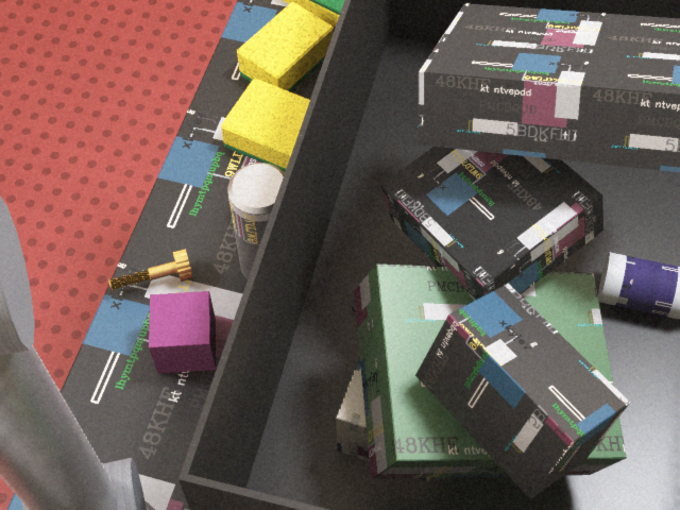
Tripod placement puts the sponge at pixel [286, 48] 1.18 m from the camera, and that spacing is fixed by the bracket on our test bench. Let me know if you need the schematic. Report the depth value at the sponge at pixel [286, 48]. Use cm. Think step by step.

Depth: about 118.0 cm (your figure)
Answer: 118.0 cm
